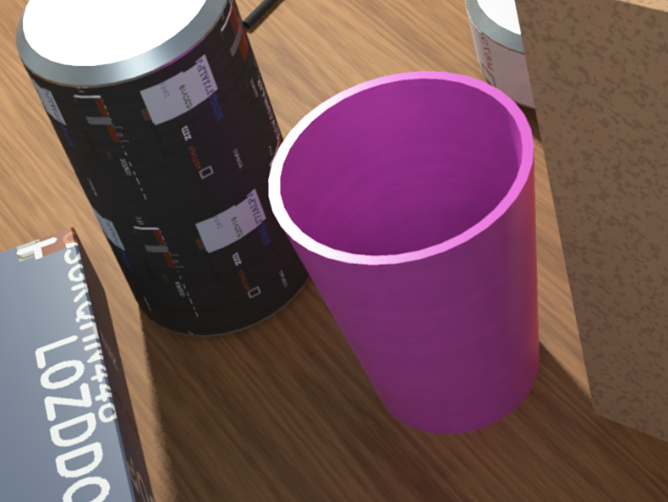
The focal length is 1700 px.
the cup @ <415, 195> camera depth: 20.6 inches
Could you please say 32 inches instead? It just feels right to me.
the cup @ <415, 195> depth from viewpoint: 20.6 inches
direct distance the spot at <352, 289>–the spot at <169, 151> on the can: 3.1 inches
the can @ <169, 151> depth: 19.9 inches
